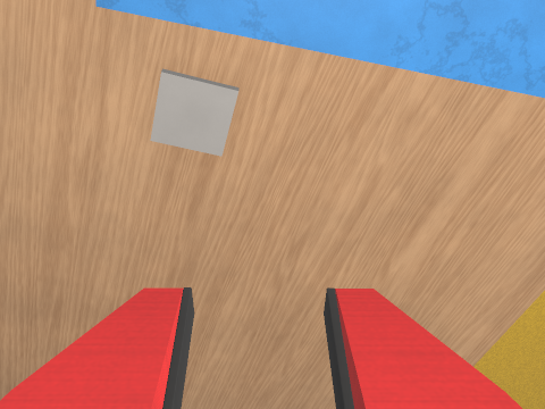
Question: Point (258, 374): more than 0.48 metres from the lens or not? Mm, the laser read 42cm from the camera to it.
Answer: No.

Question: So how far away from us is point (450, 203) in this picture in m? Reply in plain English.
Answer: 0.321 metres.

